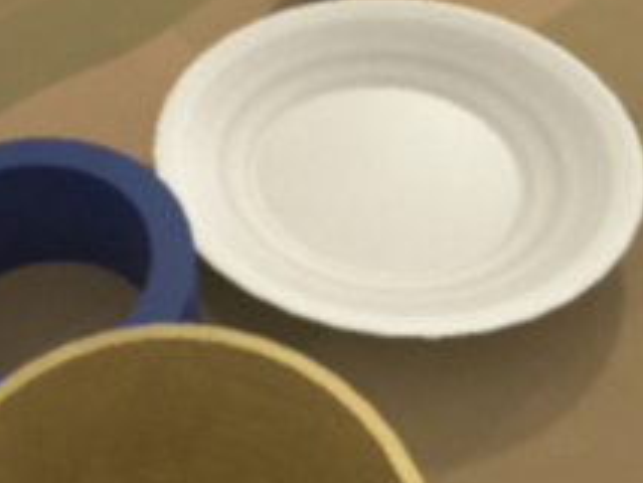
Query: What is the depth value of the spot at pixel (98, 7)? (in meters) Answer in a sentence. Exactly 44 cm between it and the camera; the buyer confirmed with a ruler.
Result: It's 0.44 metres, as stated.
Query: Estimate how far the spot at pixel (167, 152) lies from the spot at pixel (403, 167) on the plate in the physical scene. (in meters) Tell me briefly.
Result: 0.095 metres
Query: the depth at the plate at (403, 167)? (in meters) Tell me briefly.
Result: 0.373 metres from the camera.
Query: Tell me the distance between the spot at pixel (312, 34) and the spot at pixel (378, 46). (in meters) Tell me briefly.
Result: 0.03 metres
